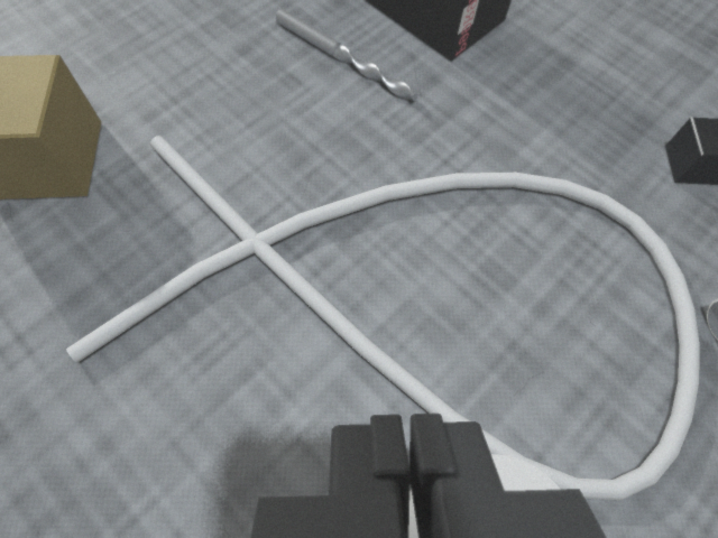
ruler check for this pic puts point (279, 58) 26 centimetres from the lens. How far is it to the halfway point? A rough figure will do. 13 centimetres
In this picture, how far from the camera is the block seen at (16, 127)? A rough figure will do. about 19 centimetres
